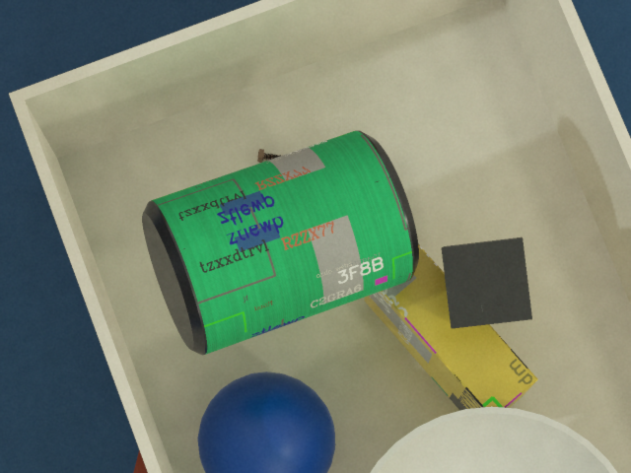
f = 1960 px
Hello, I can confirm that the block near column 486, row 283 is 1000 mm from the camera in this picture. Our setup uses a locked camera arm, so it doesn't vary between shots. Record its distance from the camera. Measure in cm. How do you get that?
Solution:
Distance from the camera ≈ 100.0 cm (from the question)
So the depth is 100.0 cm.
